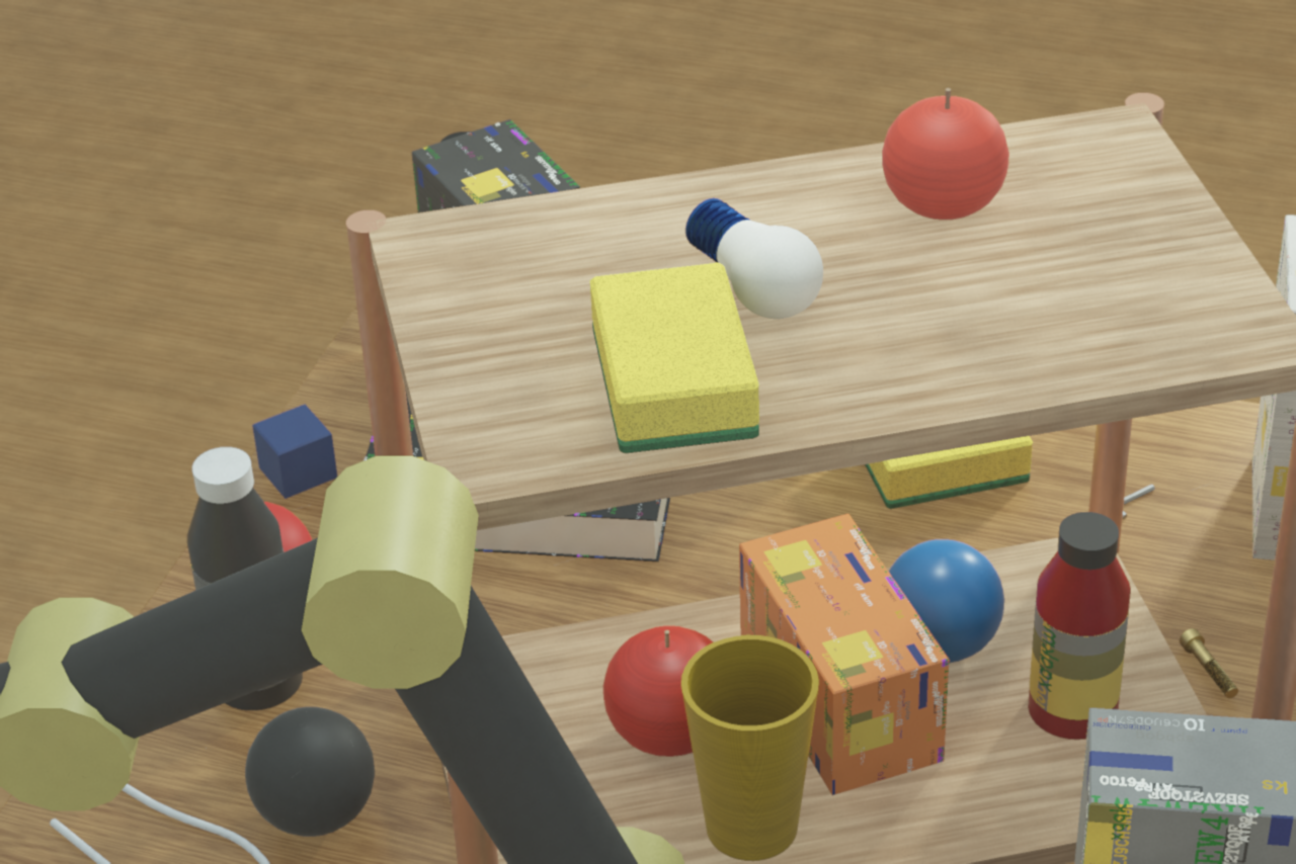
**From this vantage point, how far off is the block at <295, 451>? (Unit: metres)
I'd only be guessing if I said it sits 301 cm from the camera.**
1.6m.

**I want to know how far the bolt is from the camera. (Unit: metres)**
1.46m.

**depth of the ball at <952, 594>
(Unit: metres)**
1.42m.

